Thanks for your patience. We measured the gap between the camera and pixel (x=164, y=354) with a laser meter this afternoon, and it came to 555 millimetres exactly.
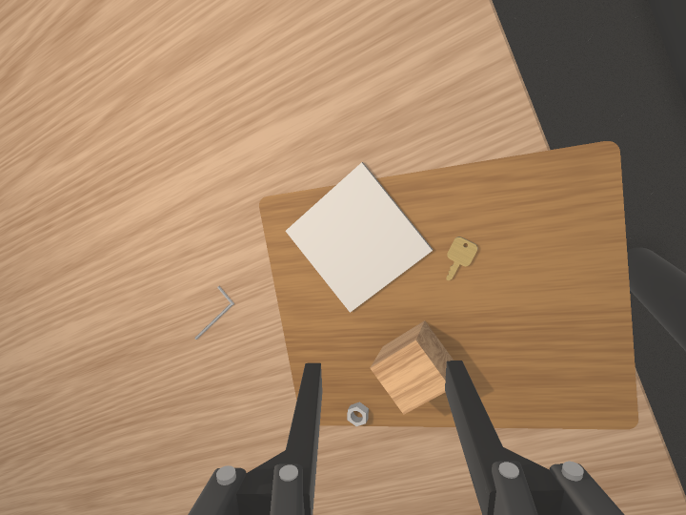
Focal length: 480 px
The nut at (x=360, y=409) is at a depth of 479 millimetres.
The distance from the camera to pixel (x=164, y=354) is 555 millimetres.
